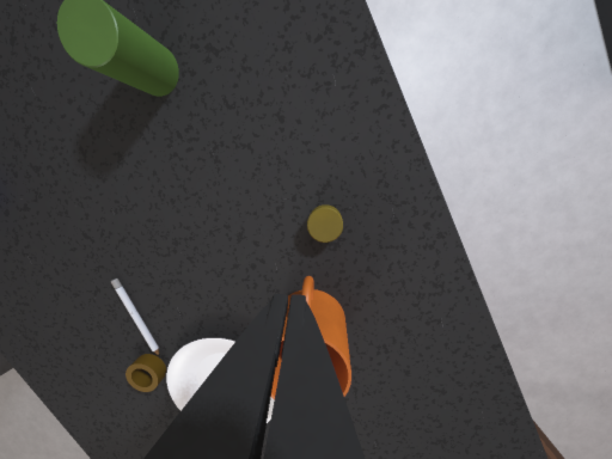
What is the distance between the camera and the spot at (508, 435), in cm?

about 33.8 centimeters

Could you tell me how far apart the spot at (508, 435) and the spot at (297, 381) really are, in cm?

about 45.7 centimeters

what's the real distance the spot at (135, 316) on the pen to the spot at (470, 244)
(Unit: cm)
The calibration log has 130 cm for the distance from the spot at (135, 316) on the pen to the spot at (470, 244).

130 centimeters

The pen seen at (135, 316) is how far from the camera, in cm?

about 32.7 centimeters

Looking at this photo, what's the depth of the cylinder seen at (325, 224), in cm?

about 25.9 centimeters

